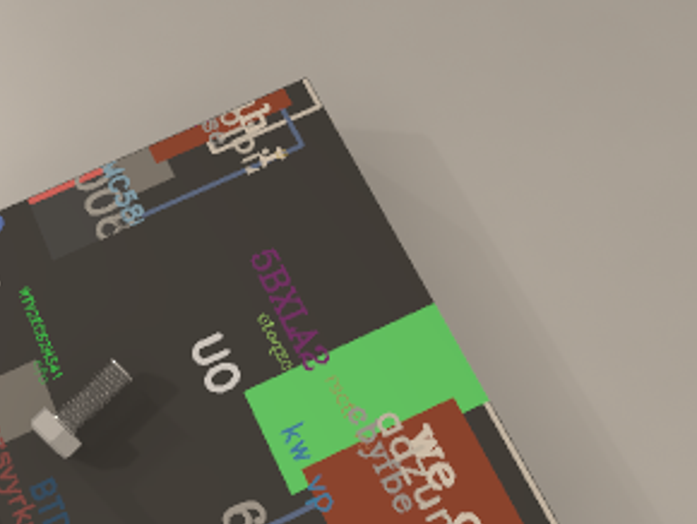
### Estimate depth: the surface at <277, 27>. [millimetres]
332

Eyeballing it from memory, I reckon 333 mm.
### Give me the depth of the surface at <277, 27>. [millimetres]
332

